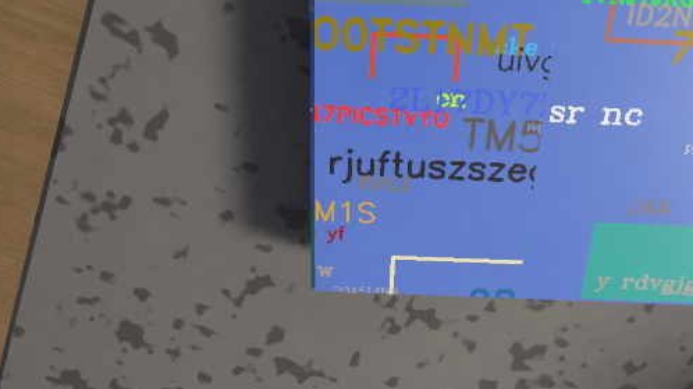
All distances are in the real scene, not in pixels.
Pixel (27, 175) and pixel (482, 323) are 0.868 meters apart.
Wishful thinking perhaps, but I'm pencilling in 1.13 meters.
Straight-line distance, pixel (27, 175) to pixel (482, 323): 0.868 meters.
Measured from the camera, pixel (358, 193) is 0.159 meters away.
